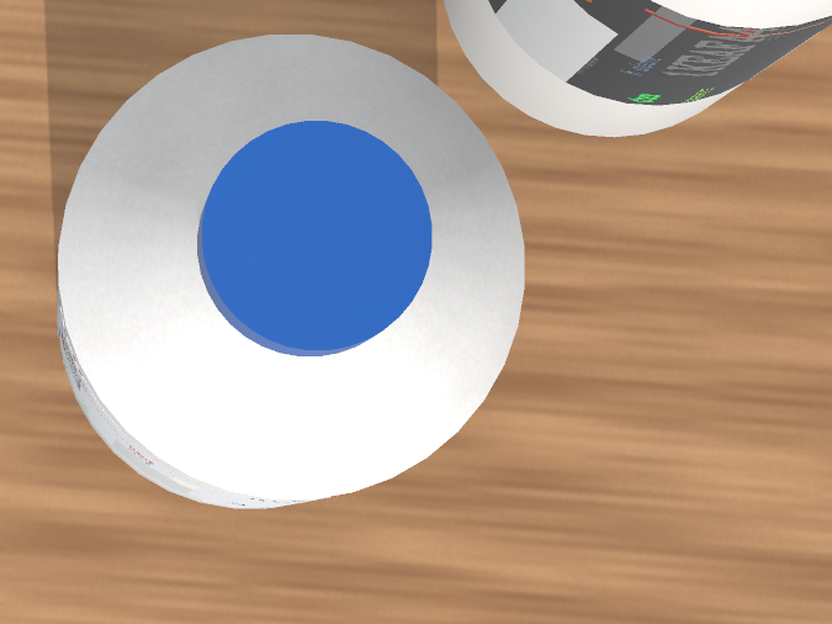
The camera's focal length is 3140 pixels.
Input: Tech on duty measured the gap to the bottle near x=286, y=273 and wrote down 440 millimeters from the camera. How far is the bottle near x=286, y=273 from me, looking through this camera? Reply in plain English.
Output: Measured from the camera, the bottle near x=286, y=273 is 440 millimeters away.
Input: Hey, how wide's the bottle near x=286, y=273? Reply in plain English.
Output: Edge to edge, the bottle near x=286, y=273 spans 72 millimeters.
